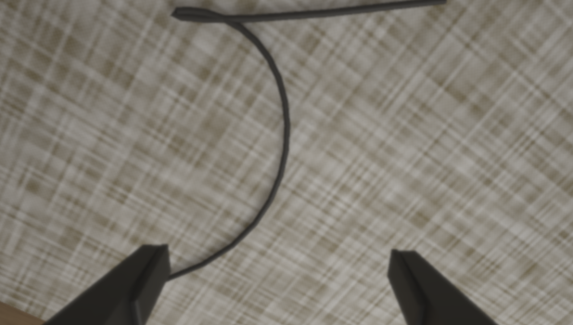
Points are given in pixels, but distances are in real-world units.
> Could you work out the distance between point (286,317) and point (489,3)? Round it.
about 20 cm
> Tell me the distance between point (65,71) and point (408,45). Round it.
about 16 cm
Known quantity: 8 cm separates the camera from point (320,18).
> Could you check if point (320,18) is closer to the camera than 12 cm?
yes
